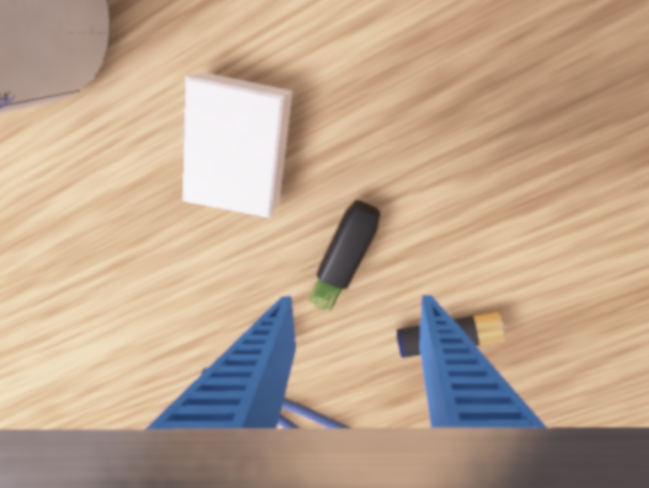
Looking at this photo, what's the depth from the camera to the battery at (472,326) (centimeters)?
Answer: 20.5
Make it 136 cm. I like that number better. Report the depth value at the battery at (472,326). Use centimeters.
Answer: 20.5
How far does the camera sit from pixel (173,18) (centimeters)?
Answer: 17.6
